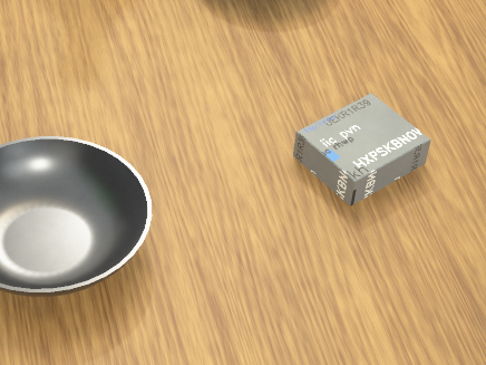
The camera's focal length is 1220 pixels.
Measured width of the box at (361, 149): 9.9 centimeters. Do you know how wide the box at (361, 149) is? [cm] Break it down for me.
True size ≈ 9.9 cm (from the question)
There's nothing to calculate: the width is 9.9 cm.
